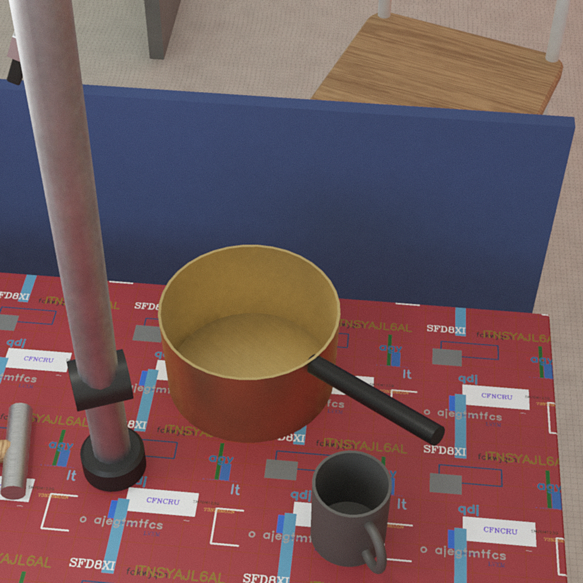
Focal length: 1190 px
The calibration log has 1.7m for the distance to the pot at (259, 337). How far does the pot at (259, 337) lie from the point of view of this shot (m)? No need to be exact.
1.7

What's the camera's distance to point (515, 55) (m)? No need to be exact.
3

